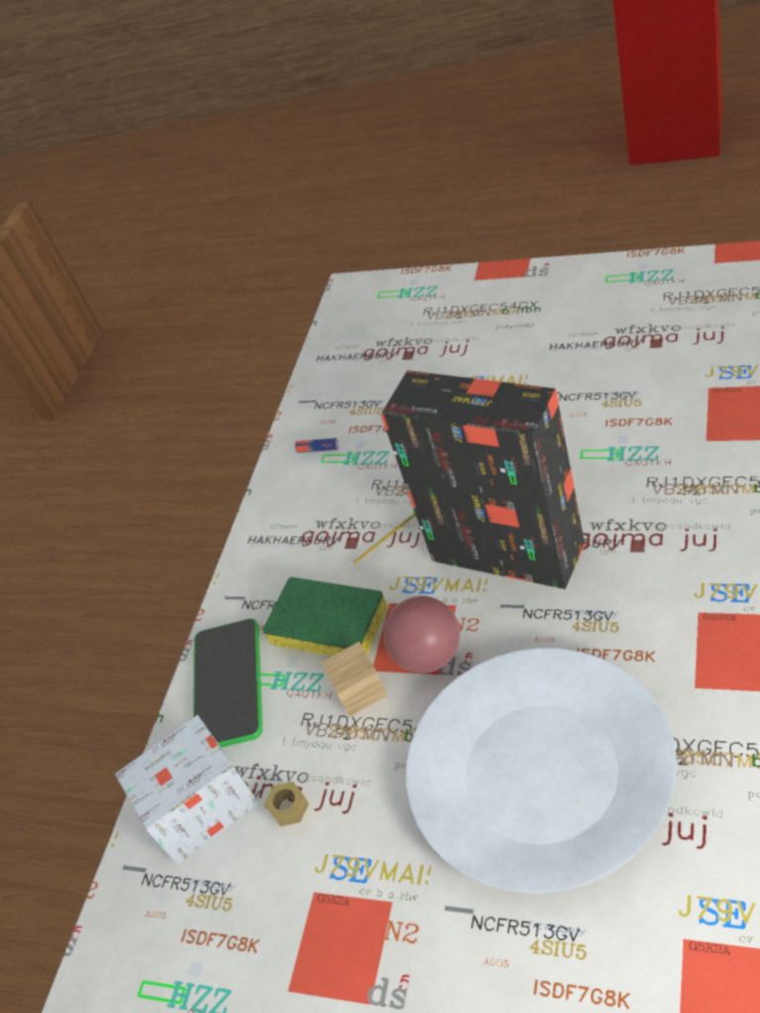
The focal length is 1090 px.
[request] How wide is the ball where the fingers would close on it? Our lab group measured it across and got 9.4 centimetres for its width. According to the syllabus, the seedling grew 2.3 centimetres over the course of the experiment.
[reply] 9.4 centimetres
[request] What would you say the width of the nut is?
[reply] 4.3 centimetres
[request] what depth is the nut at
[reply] 133.2 centimetres
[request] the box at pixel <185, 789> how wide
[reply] 12 centimetres
